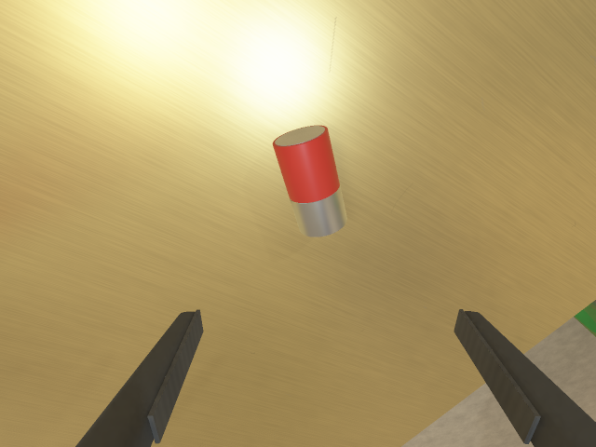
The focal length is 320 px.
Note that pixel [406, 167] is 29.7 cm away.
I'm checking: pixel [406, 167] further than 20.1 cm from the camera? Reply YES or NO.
YES
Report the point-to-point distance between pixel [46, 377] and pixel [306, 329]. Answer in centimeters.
~33.5 cm
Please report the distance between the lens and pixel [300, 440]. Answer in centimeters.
~52.9 cm
